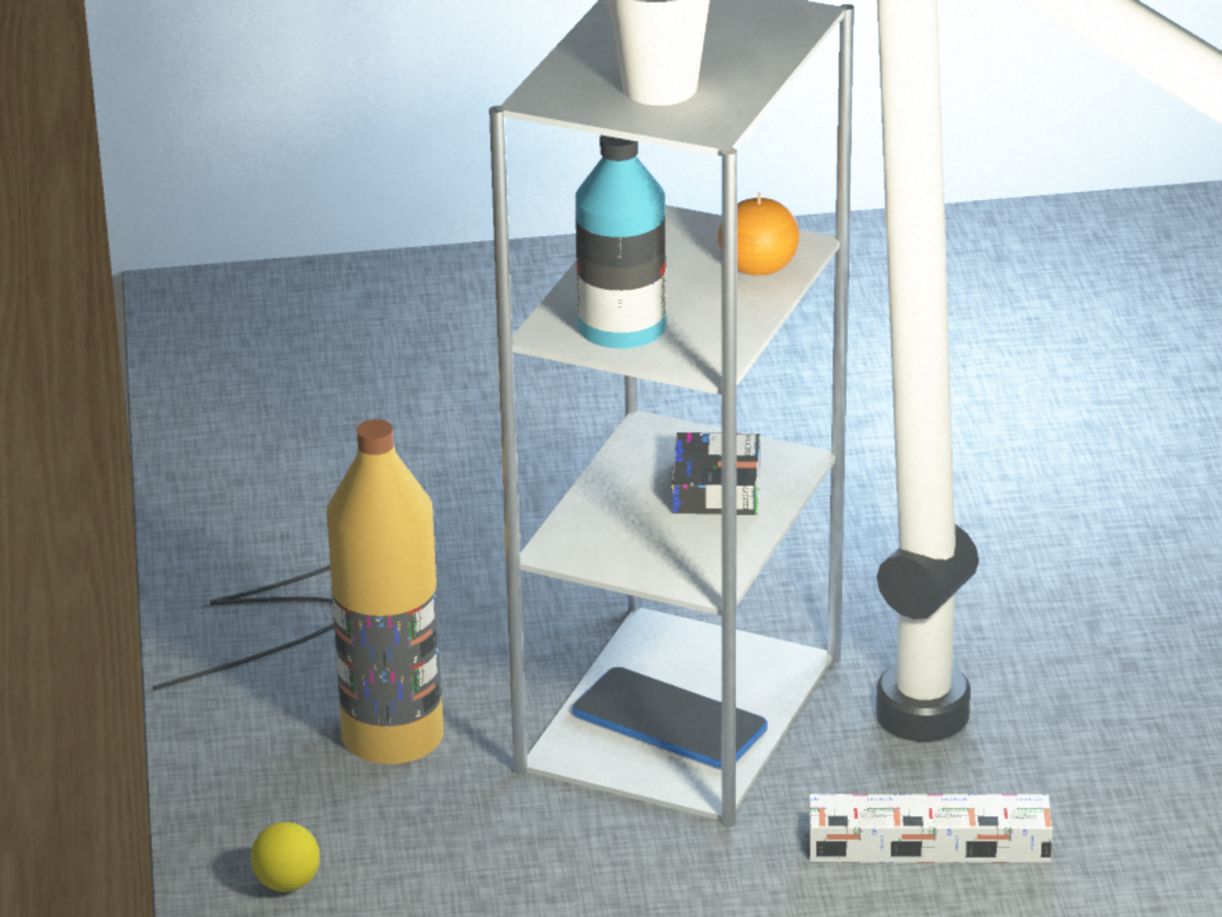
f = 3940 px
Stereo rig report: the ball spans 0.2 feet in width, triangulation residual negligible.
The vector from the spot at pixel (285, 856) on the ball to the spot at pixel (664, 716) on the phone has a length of 1.4 feet.
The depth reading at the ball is 11.7 feet.
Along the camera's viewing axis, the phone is 12.3 feet out.
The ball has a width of 0.2 feet.
